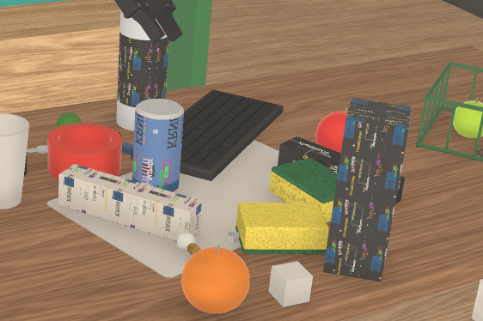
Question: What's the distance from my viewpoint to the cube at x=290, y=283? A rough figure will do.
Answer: 1.2 meters

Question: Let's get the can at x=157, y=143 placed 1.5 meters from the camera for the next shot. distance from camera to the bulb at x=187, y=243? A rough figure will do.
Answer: 1.3 meters

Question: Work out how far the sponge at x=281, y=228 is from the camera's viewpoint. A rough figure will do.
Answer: 1.3 meters

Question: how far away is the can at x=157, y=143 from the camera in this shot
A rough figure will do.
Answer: 1.4 meters

